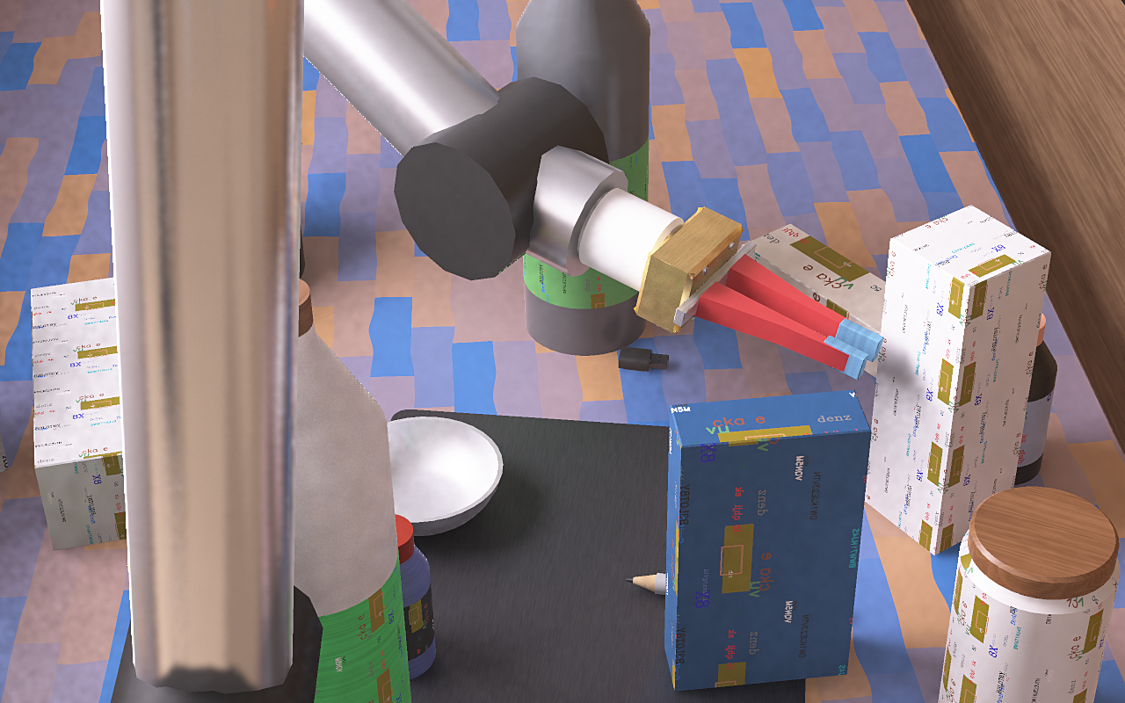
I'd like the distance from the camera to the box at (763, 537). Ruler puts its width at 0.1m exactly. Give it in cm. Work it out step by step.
Real size ≈ 10.0 cm (from the question)
Endpoints: (667, 538), (860, 542)
Apparent size = √((860 - 667)² + (542 - 538)²) = 193 px
Focal length ≈ 1890 px
Depth = focal length × real size / apparent size = 1890 × 10.0 / 193 = 97.9 cm
